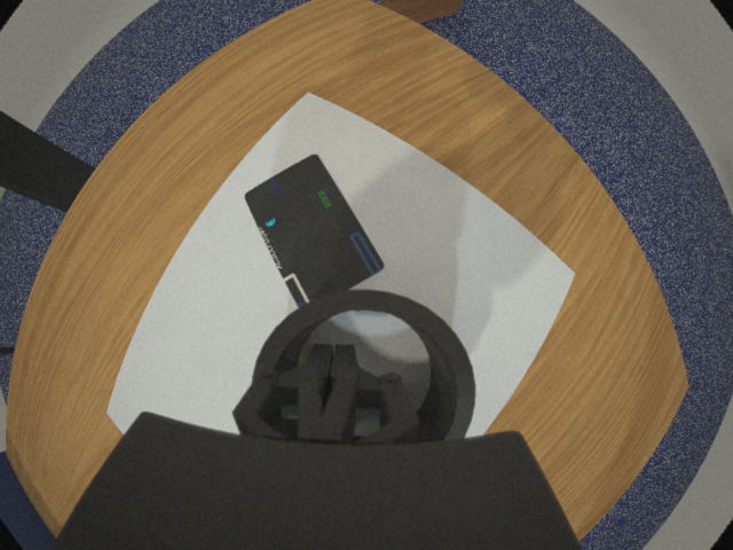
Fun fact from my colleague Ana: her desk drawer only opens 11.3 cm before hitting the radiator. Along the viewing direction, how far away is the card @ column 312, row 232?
about 15.4 cm
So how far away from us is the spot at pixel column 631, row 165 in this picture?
about 113 cm
